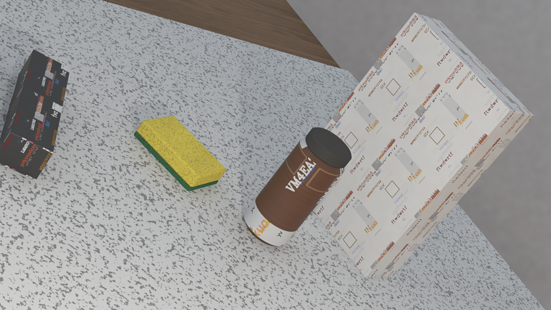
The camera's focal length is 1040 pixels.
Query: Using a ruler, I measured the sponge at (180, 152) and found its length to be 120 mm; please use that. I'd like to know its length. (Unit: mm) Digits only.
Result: 120
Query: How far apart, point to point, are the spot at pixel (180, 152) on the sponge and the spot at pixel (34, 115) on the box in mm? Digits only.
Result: 230
